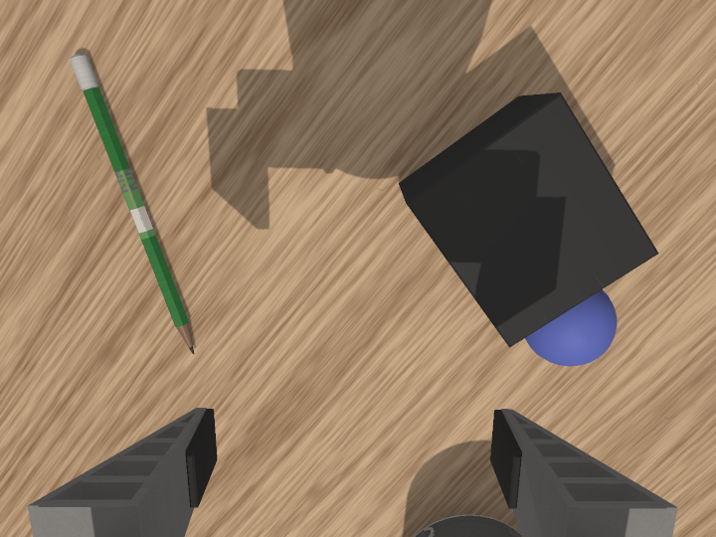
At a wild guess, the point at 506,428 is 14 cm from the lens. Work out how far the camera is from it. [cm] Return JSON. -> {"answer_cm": 15.4}
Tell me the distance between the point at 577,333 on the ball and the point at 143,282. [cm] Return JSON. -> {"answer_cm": 19.7}
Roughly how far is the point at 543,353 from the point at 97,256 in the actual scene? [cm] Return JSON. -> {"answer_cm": 20.9}
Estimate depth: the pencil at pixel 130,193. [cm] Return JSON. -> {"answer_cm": 24.6}
